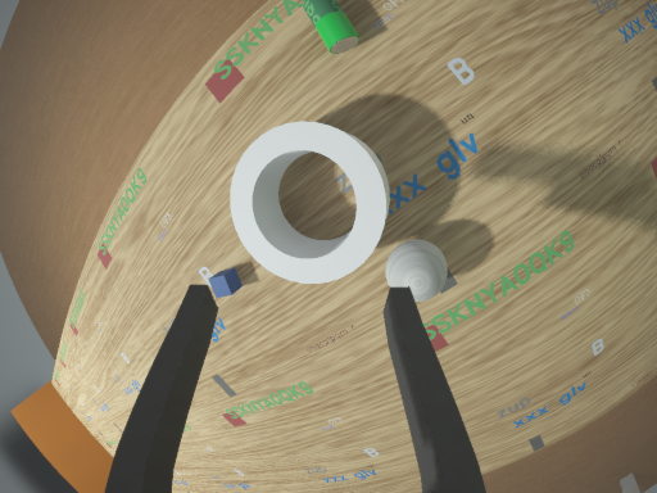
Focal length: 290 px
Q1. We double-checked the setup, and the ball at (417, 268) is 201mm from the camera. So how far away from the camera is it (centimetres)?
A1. 20.1

